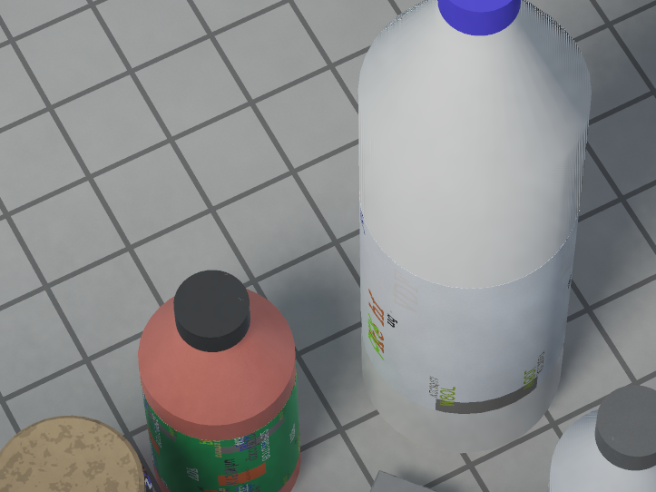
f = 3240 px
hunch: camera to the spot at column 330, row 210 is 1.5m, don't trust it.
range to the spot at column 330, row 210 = 1.46m
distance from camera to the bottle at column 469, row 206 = 1.21m
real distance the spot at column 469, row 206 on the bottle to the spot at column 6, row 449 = 0.21m
